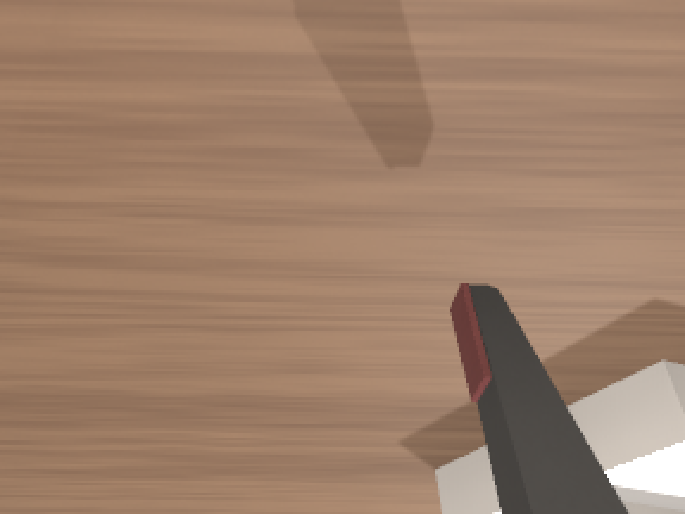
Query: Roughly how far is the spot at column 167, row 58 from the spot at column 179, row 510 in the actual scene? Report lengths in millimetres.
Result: 205
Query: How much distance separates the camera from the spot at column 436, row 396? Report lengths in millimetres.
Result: 187
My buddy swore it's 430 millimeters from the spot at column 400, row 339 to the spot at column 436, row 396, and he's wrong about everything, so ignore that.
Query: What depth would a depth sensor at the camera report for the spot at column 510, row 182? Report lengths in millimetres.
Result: 119
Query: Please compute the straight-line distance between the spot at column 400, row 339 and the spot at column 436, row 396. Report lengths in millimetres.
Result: 33
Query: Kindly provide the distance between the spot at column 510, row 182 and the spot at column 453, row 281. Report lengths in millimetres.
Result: 29
